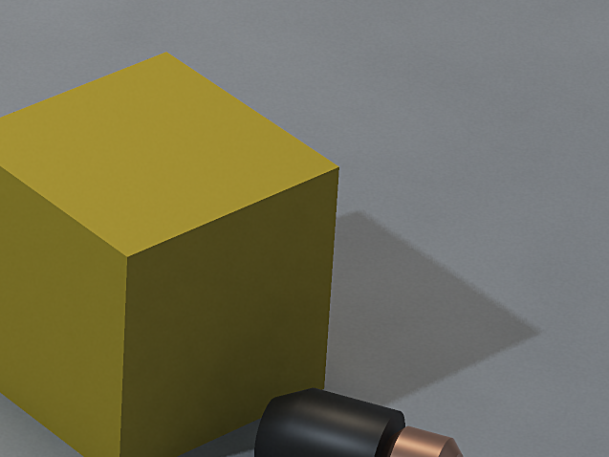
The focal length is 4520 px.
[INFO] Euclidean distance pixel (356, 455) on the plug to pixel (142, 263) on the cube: 5.6 cm
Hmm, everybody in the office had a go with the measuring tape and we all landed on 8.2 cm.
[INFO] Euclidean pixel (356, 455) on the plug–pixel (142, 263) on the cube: 8.2 cm
